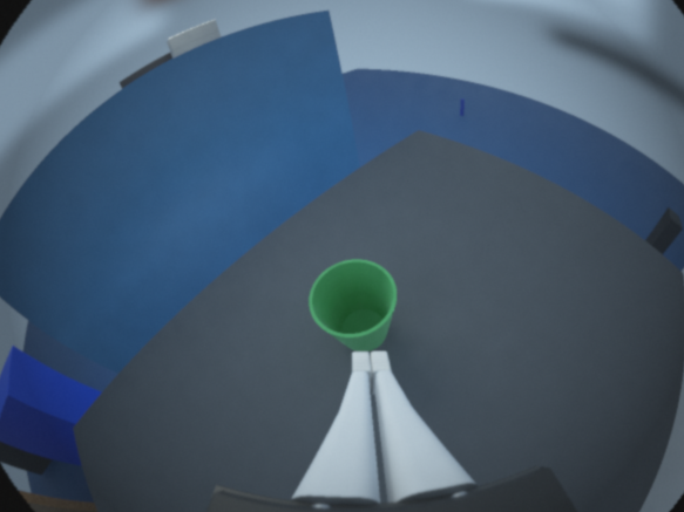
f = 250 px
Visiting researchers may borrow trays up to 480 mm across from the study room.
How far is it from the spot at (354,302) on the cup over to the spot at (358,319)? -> 22 mm
